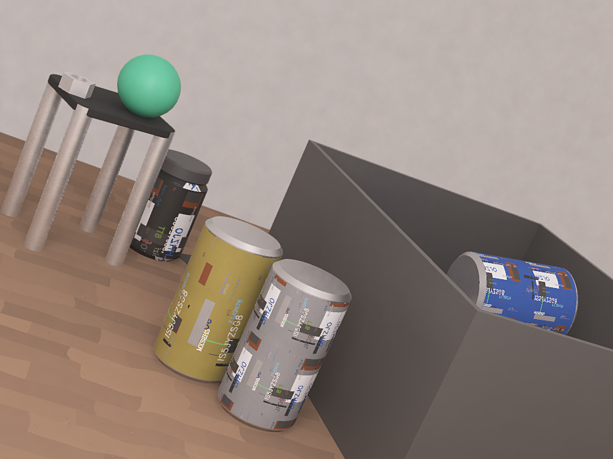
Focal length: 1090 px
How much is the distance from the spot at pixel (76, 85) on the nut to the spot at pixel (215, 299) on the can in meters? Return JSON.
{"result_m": 0.259}
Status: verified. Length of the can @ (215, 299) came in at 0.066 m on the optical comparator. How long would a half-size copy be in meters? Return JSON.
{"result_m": 0.033}
